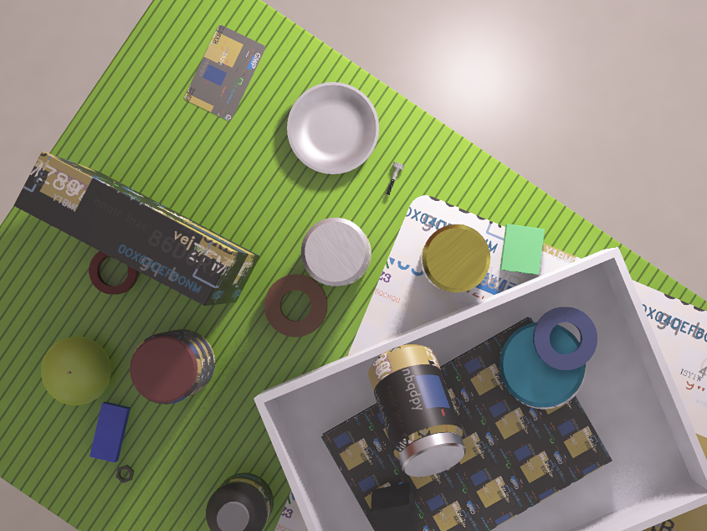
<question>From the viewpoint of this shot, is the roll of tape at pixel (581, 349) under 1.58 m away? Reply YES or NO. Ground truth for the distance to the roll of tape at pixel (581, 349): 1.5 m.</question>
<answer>YES</answer>
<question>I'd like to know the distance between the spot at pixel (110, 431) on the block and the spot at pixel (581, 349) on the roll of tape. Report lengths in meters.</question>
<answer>0.43</answer>
